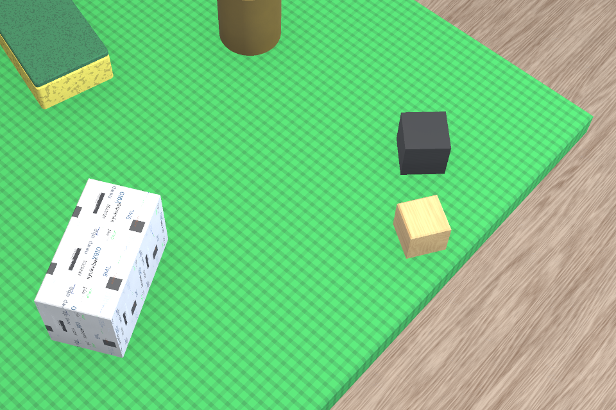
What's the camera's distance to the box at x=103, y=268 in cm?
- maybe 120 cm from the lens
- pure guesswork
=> 78.1 cm
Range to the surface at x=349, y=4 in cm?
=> 103 cm
